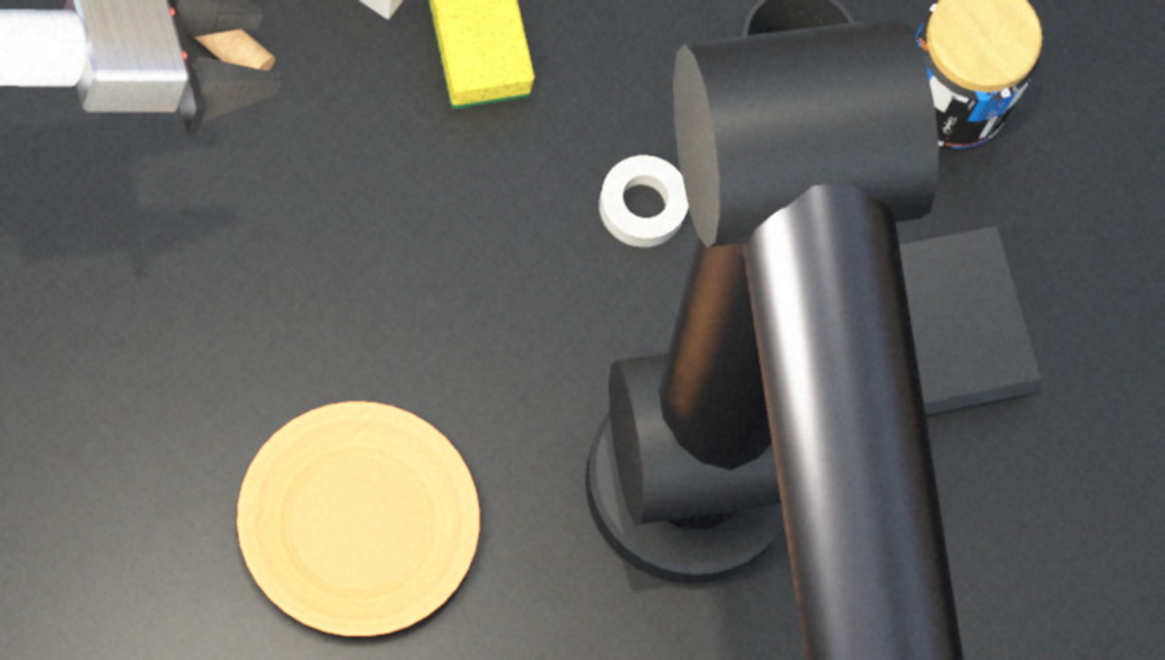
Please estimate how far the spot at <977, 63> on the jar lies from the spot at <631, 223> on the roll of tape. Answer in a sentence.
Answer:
A string stretched from the spot at <977, 63> on the jar to the spot at <631, 223> on the roll of tape would measure 0.25 meters.
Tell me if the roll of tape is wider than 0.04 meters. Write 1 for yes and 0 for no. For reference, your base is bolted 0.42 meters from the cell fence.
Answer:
1
